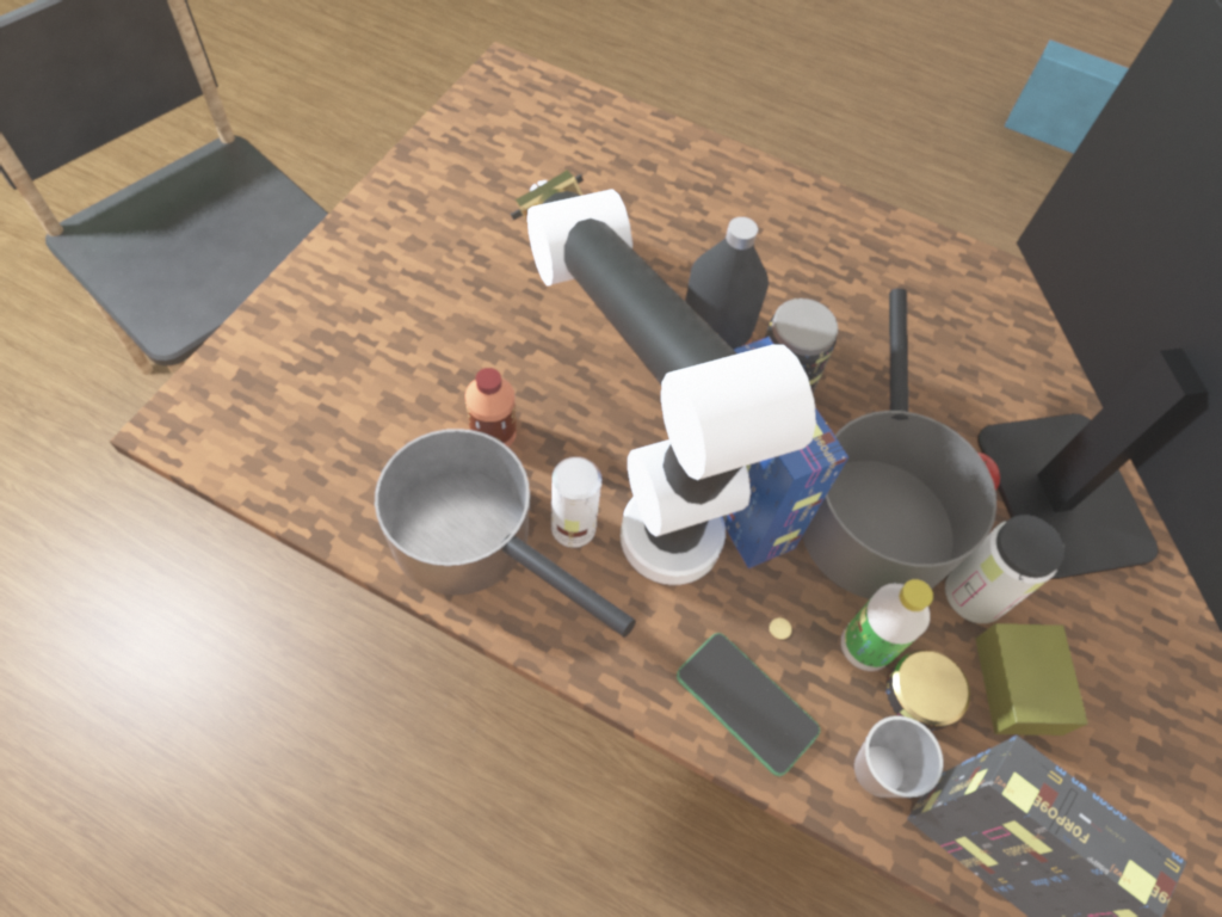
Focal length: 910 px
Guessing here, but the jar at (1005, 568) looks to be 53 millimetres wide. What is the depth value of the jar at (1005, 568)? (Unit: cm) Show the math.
True size ≈ 7.0 cm
Edge pixels: (981, 546), (1029, 594)
Apparent size = √((1029 - 981)² + (594 - 546)²) = 68 px
Distance = focal length × true size / apparent size = 910 × 7.0 / 68 = 93.7 cm
